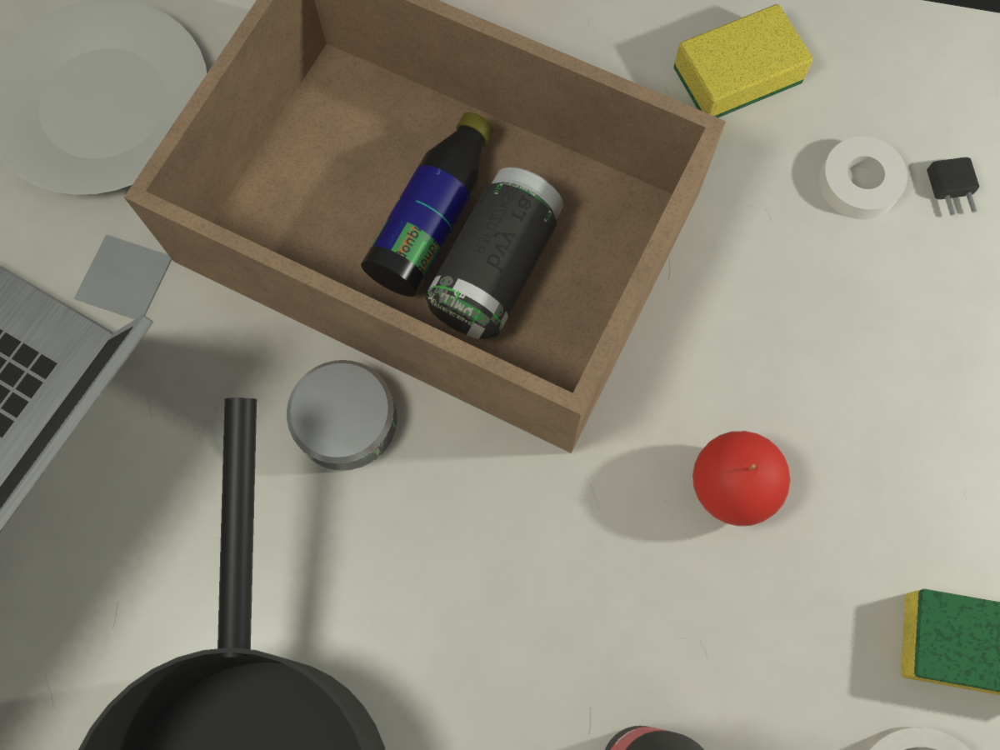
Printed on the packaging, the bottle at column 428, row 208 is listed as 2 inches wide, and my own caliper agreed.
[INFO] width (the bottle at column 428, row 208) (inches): 2
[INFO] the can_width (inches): 3.3
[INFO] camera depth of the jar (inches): 32.4
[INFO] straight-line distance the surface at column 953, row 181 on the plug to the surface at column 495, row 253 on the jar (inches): 16.3
